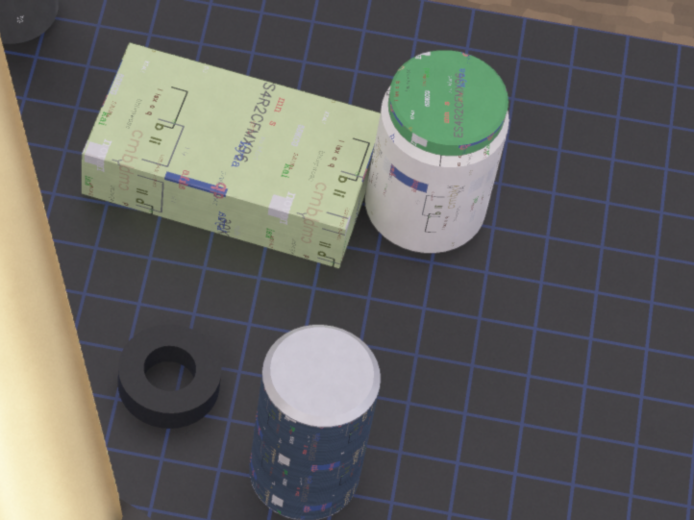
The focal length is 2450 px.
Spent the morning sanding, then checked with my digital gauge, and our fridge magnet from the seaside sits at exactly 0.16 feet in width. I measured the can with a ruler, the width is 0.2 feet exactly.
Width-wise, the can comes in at 0.2 feet.
